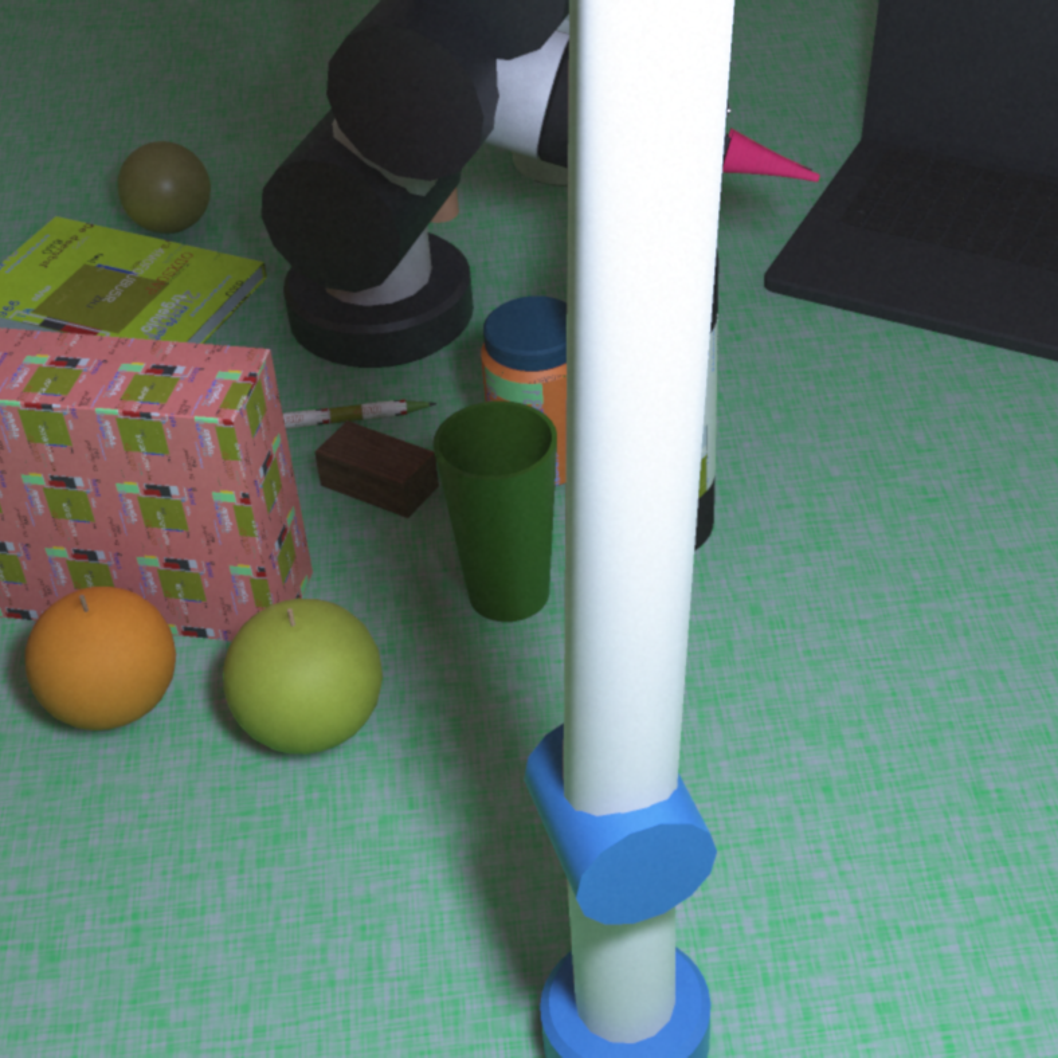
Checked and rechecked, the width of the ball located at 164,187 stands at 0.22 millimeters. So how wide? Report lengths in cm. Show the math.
0.22 millimeters can't be right, so I'll go by the picture.
Distance from the camera ≈ 127.8 cm
Endpoints: (117, 187), (210, 187)
Size in the image = 210 − 117 = 93 px
Focal length ≈ 1770 px
Actual size = distance from the camera × size in the image ÷ focal length = 127.8 × 93 ÷ 1770 = 6.7 cm
